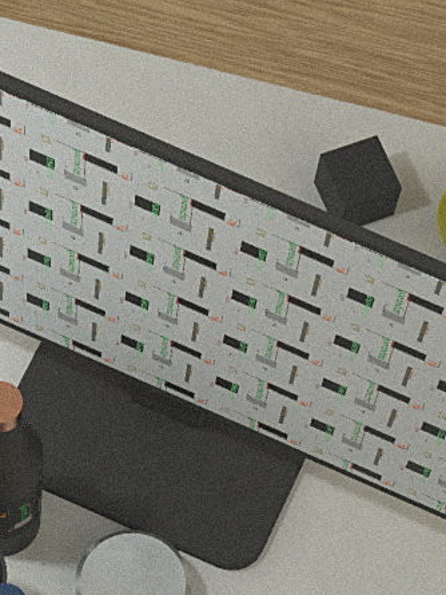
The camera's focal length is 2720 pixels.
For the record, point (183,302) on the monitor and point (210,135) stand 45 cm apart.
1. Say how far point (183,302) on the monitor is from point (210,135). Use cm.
45
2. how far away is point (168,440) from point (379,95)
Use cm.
134
